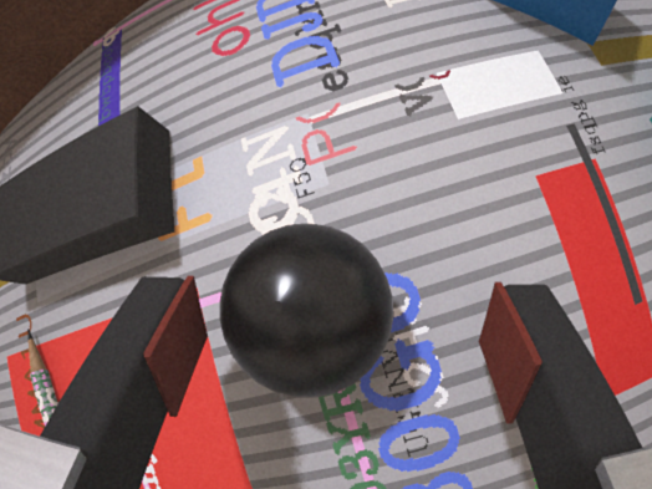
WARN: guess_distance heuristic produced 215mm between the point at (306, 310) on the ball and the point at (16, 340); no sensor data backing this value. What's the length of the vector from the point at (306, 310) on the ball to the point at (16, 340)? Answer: About 164mm.
